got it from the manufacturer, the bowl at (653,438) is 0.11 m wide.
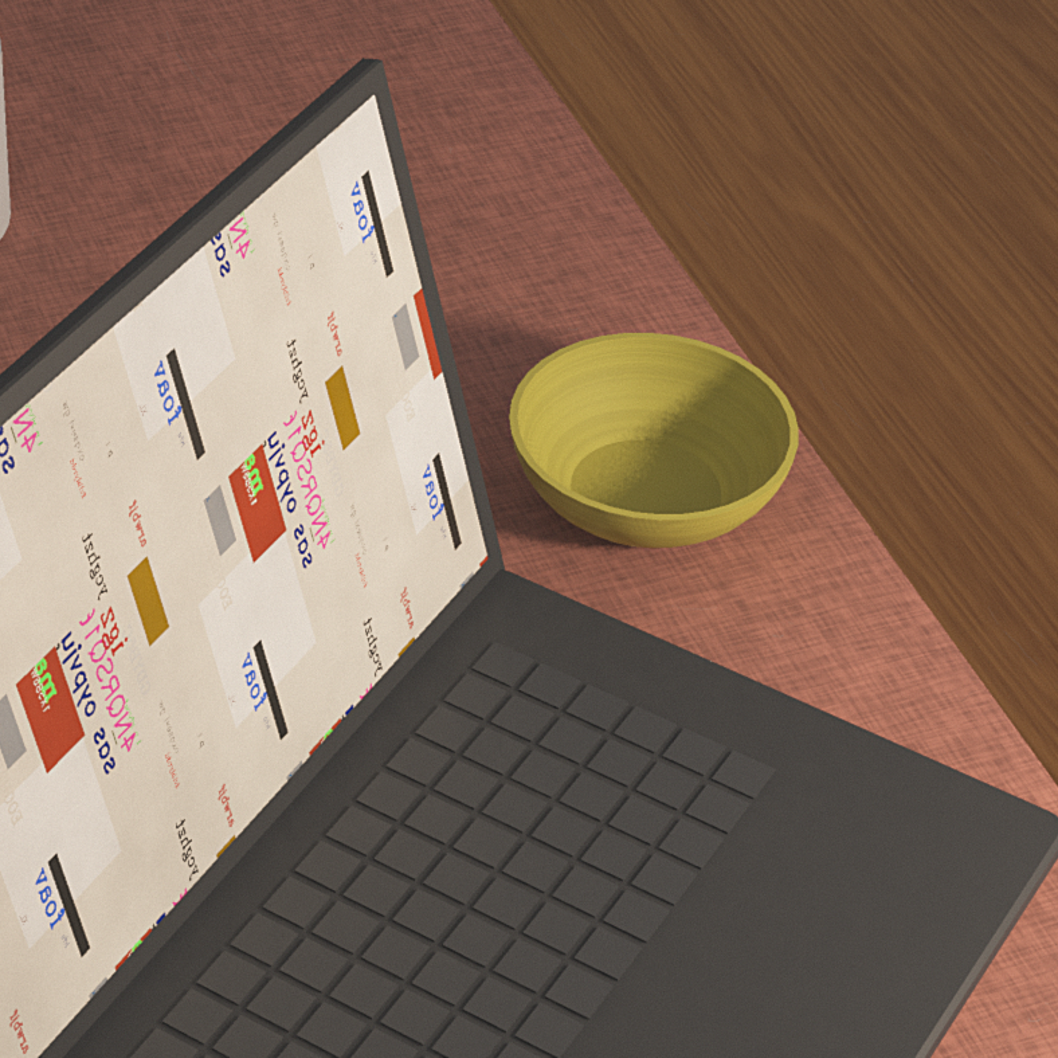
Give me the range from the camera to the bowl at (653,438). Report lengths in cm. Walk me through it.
Physical span ≈ 11.0 cm (as stated)
Opposite edges: (513, 440), (796, 440)
Apparent span = 796 − 513 = 283 px
Focal length ≈ 3190 px
Depth = focal length × physical span / apparent span = 3190 × 11.0 / 283 = 124.0 cm
